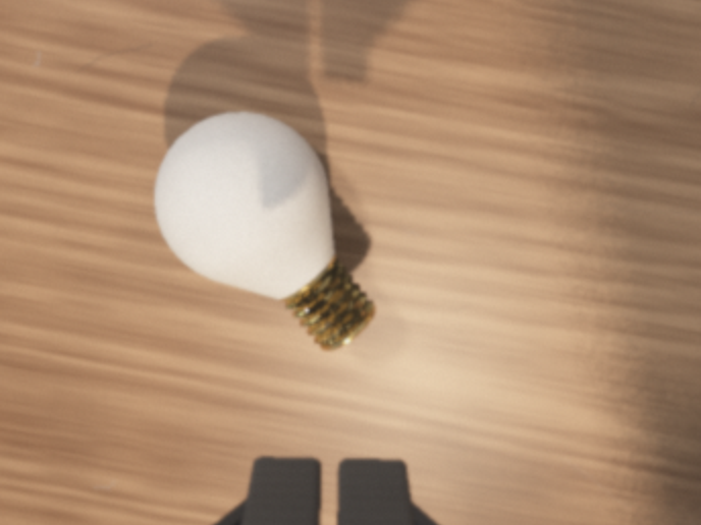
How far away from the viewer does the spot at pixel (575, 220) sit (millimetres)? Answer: Around 196 mm
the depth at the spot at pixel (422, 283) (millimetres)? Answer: Around 203 mm
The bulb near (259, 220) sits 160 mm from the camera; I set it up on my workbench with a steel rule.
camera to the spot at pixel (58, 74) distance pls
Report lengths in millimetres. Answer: Around 188 mm
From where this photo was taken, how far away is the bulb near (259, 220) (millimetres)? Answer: 160 mm
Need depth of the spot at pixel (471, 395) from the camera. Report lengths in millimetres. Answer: Around 214 mm
